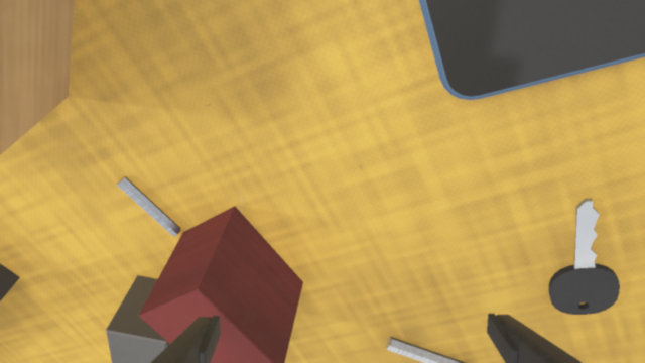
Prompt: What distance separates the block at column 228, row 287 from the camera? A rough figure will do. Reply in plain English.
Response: Seen from the camera, the block at column 228, row 287 lies at a depth of 19 centimetres.

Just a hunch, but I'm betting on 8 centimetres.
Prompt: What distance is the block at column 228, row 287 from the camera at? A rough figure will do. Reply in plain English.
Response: In camera coordinates, the block at column 228, row 287 has a depth of 19 centimetres.

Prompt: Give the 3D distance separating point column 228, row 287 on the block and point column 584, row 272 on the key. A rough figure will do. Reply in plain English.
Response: As the crow flies, point column 228, row 287 on the block to point column 584, row 272 on the key is 13 centimetres.

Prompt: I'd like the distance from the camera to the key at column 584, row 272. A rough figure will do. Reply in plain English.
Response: The key at column 584, row 272 sits 20 centimetres from the camera.

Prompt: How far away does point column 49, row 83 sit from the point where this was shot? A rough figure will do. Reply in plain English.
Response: Point column 49, row 83 is at a depth of 18 centimetres.

